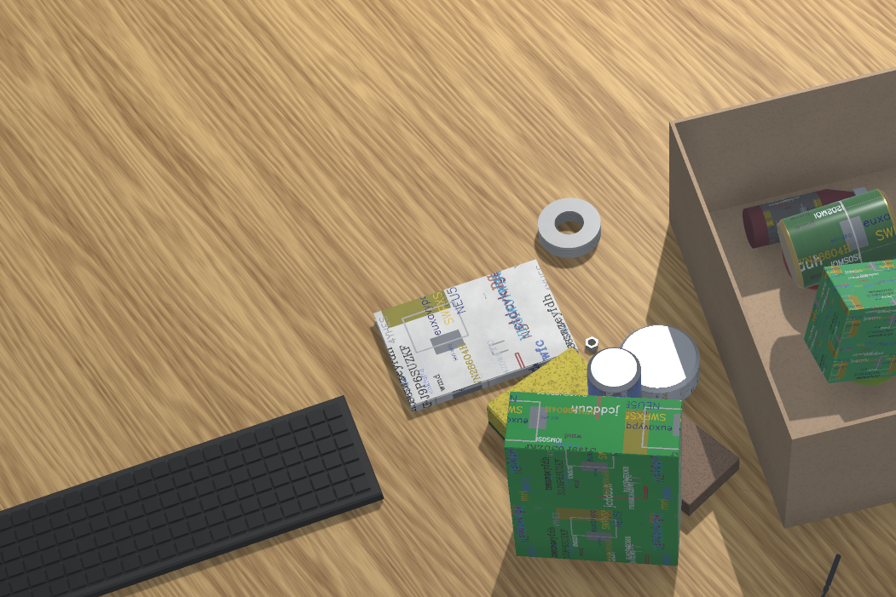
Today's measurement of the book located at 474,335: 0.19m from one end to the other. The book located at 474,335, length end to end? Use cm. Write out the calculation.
Physical span = 19.0 cm (given)
Answer: 19.0 cm
